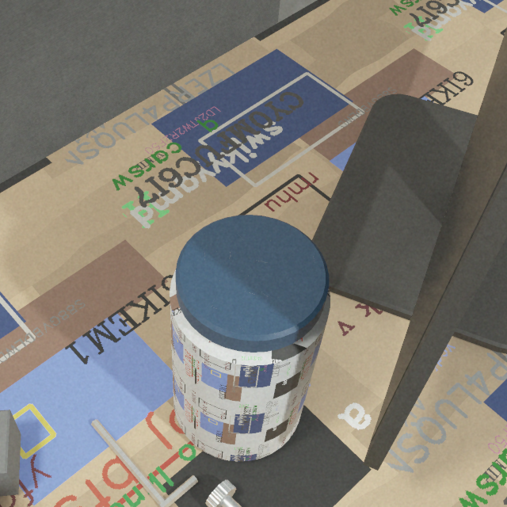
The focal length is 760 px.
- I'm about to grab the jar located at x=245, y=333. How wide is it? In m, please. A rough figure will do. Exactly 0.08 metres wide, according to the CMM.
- 0.08 metres
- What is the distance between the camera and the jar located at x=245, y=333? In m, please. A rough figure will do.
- around 0.37 metres
